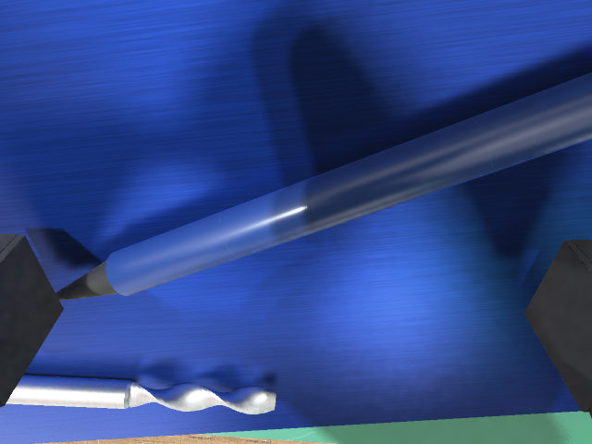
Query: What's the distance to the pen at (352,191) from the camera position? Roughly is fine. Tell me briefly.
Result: Somewhere near 7 centimeters.
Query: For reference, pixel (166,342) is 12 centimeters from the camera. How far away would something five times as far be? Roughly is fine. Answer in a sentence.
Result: Going by the figure you gave, it's 60 centimeters.
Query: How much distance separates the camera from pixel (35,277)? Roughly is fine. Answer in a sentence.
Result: It's 9 centimeters away.
